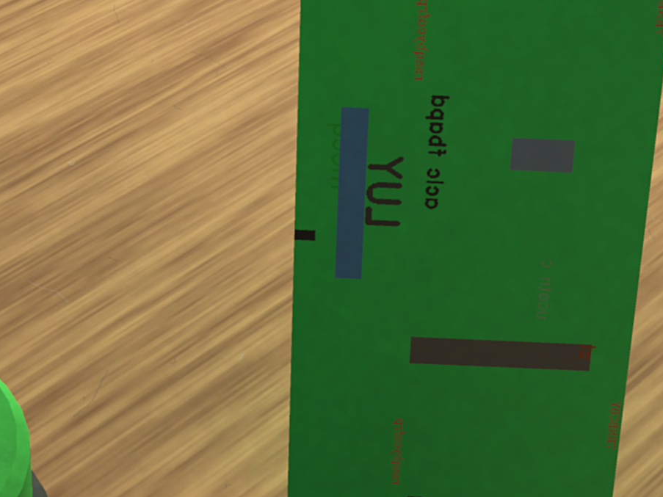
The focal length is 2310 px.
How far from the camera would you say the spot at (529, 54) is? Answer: 0.426 metres
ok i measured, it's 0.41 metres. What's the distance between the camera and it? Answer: 0.41 metres
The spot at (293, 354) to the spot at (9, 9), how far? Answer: 0.359 metres
